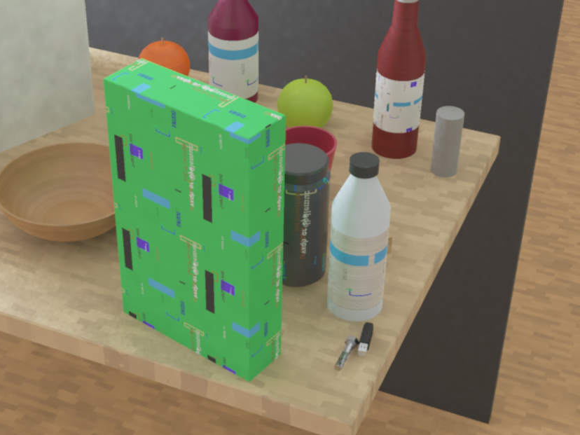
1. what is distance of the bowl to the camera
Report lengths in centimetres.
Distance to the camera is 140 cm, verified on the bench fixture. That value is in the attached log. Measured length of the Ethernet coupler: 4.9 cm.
140
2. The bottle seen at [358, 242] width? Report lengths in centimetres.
5.9
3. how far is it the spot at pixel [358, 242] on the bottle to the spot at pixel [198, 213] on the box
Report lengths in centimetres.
18.6
